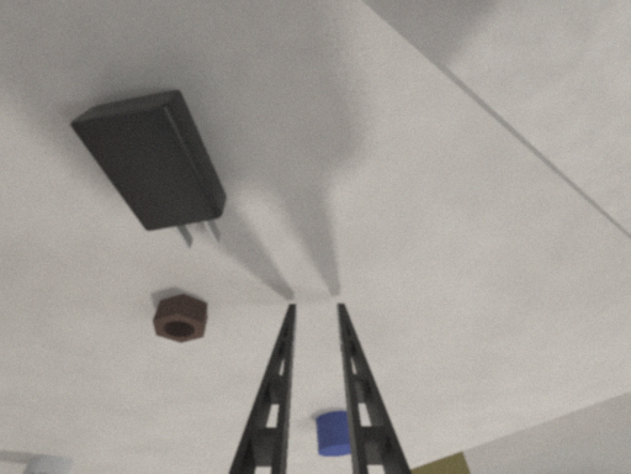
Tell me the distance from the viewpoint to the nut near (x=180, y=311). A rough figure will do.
0.16 meters
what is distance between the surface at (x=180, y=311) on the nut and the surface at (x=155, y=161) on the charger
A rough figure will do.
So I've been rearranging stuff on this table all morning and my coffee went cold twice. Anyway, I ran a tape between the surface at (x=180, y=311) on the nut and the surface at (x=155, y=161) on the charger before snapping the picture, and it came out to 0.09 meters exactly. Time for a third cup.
0.09 meters
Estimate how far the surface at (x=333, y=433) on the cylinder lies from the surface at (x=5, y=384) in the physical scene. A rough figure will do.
0.27 meters
